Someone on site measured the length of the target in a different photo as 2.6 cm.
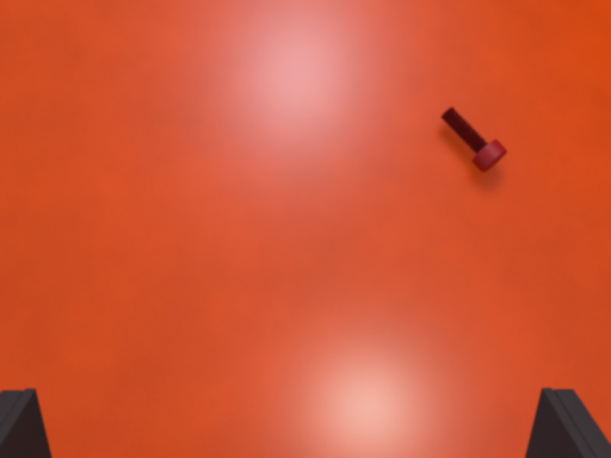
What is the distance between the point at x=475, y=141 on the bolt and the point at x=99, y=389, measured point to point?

19.7 cm

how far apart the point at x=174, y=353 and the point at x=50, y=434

5.5 cm

